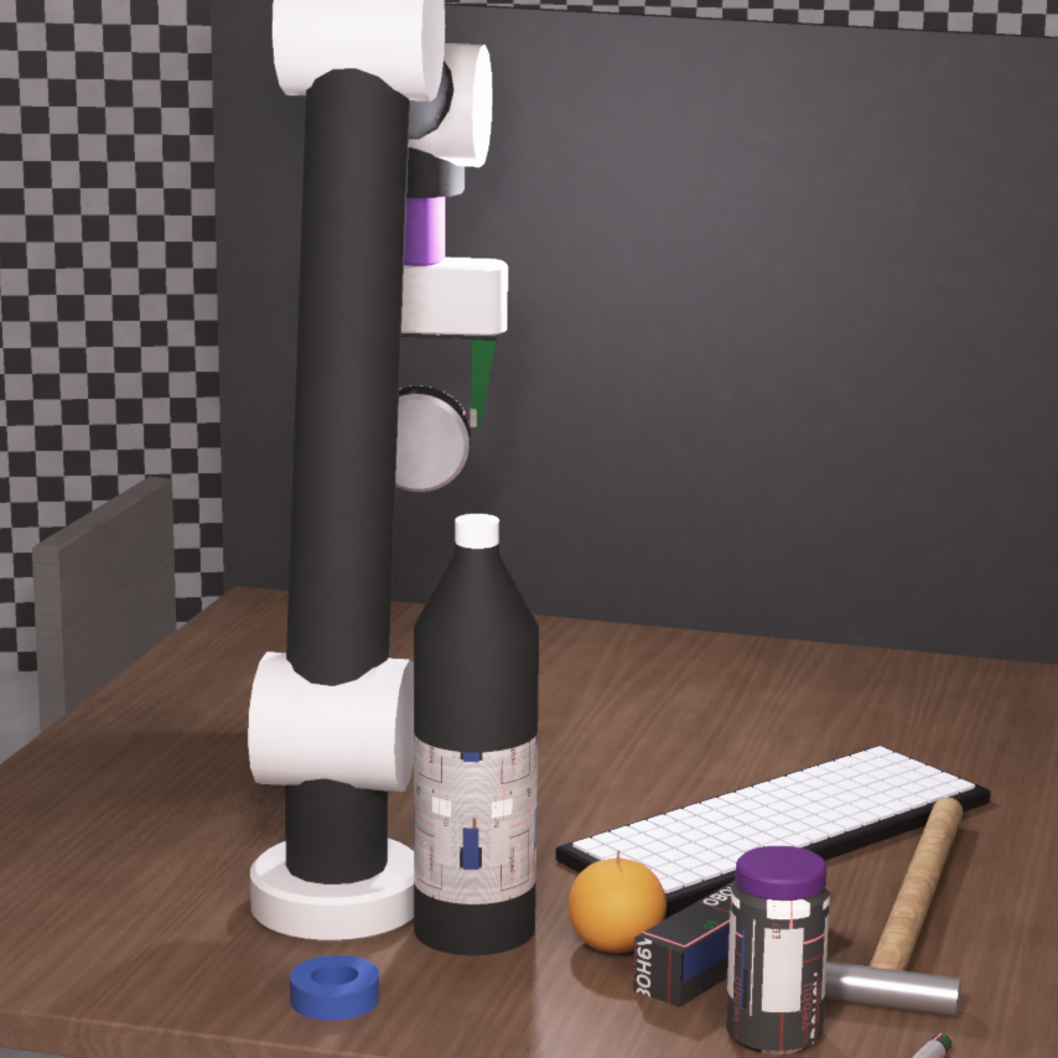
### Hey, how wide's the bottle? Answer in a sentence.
For the bottle, the width is 0.09 metres.

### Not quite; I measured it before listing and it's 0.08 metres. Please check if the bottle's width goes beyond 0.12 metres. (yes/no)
no

